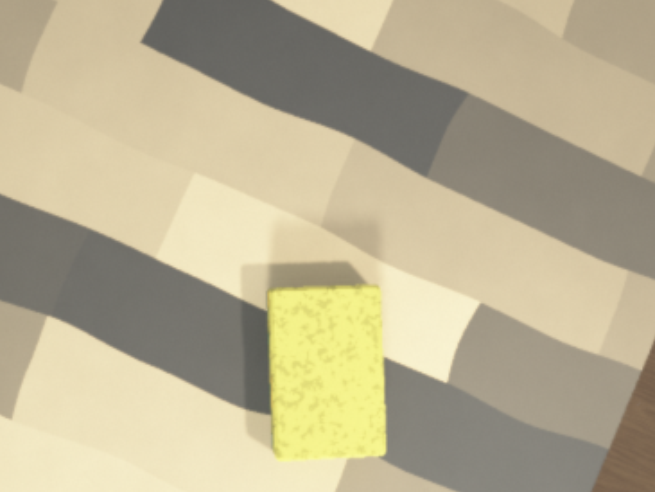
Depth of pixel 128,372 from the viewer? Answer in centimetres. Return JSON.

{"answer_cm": 41.9}

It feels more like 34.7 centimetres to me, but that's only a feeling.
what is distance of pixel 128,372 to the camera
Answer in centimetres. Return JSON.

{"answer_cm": 41.9}

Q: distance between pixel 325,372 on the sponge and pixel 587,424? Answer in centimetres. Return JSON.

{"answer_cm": 16.7}

